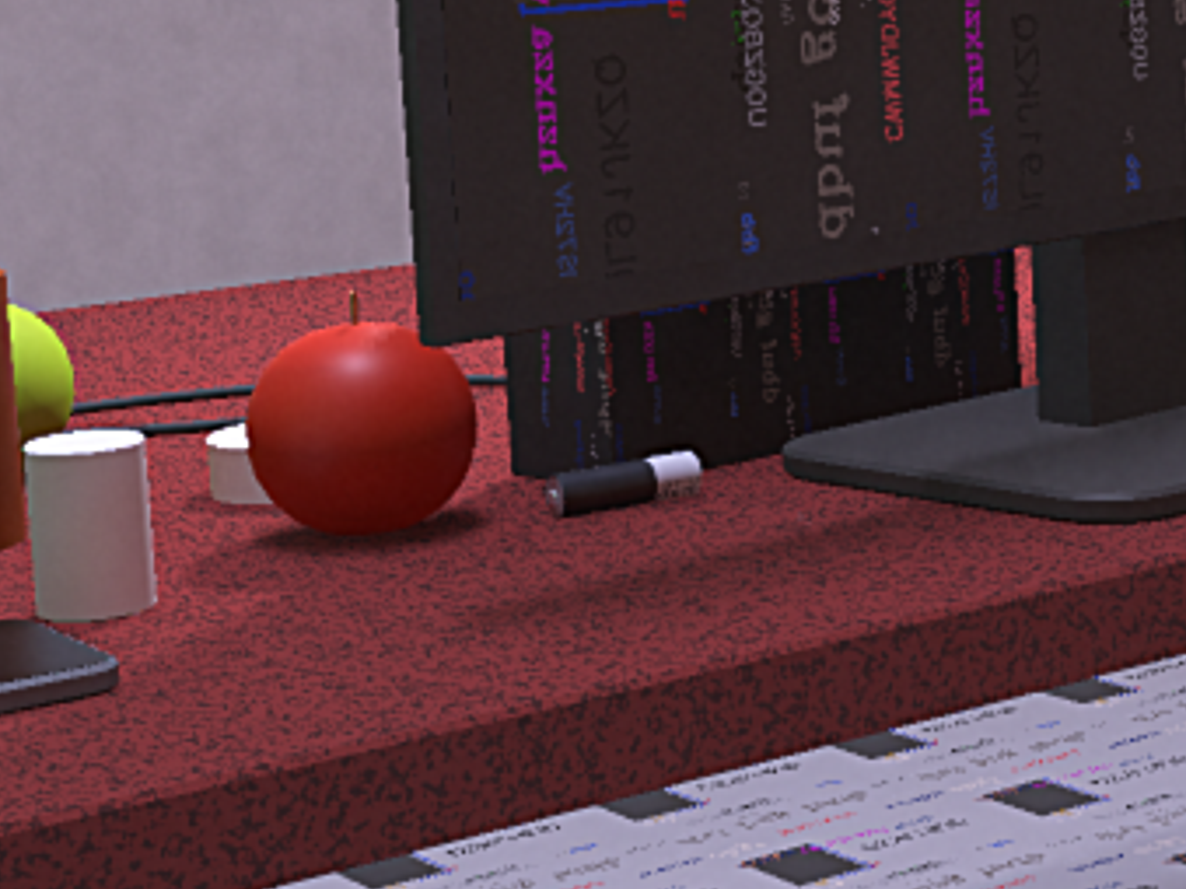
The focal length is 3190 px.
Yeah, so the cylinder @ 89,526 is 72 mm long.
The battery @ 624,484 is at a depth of 1380 mm.
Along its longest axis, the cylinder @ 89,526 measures 72 mm.
